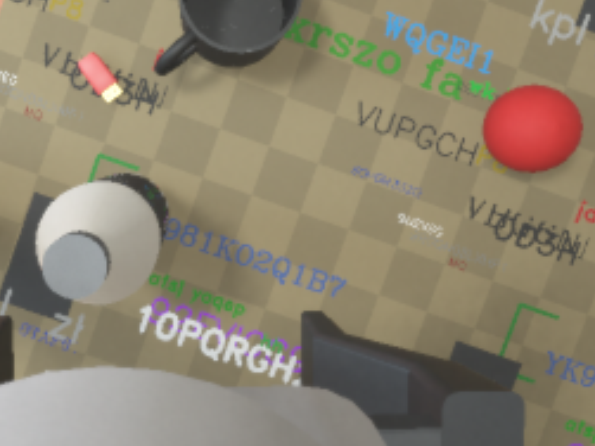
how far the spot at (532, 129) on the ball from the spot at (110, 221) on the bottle Estimated: 310 mm.
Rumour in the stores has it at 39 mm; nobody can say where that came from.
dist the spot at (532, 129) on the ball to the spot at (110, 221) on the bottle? Roughly 310 mm in a straight line.
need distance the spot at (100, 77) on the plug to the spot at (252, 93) Around 122 mm, point to point.
